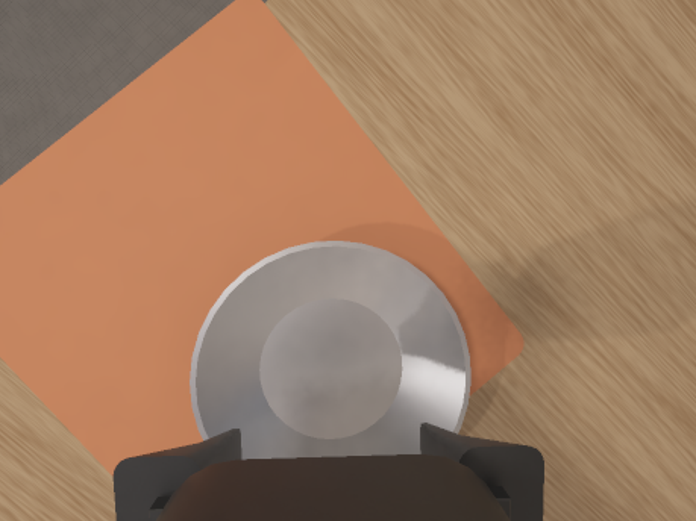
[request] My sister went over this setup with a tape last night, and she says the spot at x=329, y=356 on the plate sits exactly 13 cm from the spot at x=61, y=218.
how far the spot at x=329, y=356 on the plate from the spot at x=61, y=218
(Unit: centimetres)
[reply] Straight line: 13 cm.
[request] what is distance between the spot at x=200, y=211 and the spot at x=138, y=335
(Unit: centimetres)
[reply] Straight line: 6.1 cm.
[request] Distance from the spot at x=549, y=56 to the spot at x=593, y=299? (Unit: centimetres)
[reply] It comes to 11.5 cm.
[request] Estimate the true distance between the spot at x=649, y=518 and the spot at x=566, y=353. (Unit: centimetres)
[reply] 9.7 cm
